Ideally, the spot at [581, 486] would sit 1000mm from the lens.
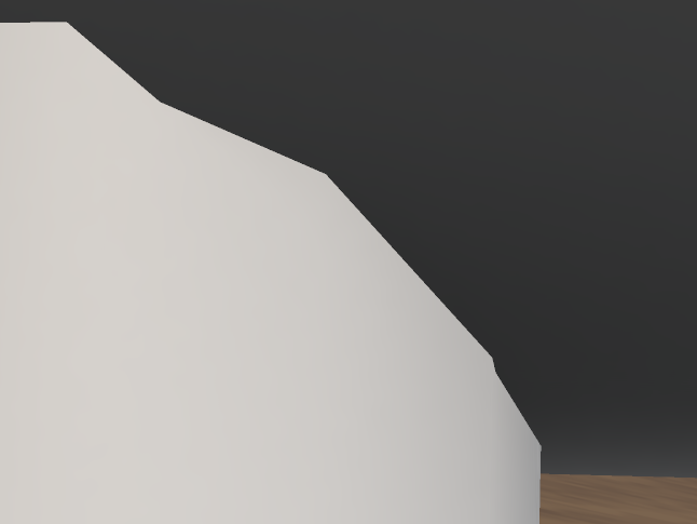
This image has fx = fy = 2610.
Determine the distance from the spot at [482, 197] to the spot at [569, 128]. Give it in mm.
8
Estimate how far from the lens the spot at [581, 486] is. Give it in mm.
1310
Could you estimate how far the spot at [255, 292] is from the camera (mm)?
171
